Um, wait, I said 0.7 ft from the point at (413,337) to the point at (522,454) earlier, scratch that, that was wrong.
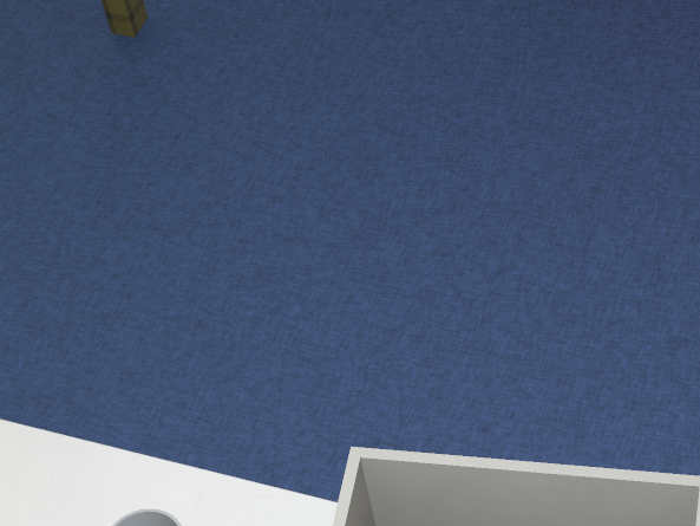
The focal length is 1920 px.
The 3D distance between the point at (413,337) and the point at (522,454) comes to 0.8 ft.
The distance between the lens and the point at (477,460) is 5.1 ft.
